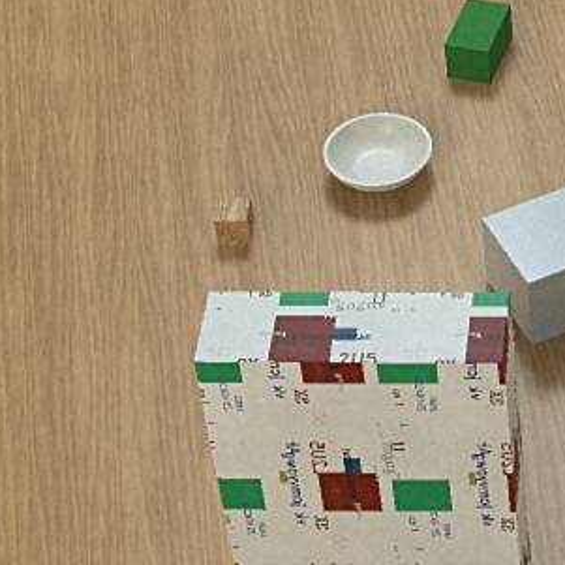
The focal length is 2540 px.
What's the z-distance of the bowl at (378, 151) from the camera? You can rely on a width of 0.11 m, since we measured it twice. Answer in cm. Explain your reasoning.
Physical size = 11.0 cm, as given
Endpoints: (323, 152), (430, 152)
Apparent size = 430 - 323 = 107 px
Depth = focal length · physical size / apparent size = 2540 · 11.0 / 107 = 261.1 cm
